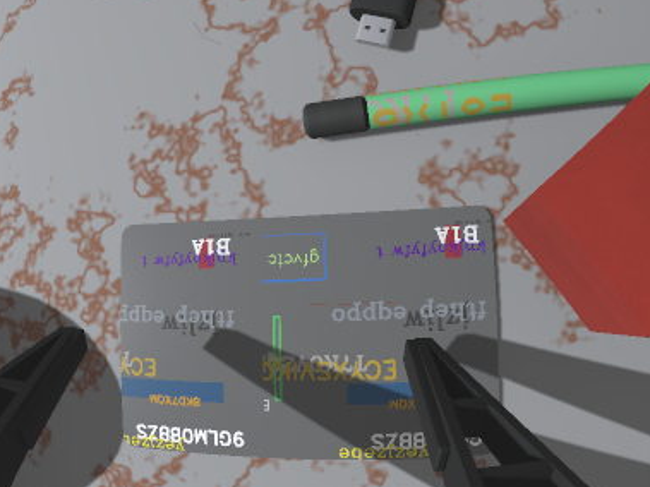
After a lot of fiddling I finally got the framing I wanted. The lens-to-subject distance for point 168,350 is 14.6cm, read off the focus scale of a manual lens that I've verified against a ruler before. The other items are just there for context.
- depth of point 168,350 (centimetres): 14.6
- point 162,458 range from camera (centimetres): 14.4
